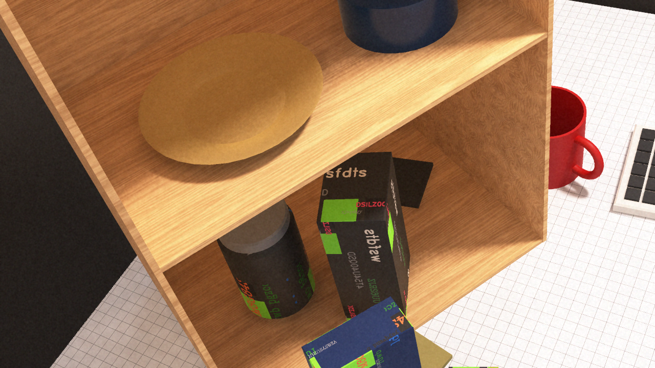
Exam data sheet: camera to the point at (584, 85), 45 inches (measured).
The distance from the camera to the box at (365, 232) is 32.4 inches.
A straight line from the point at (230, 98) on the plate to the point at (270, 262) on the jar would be 8.3 inches long.
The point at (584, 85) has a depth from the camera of 45 inches.
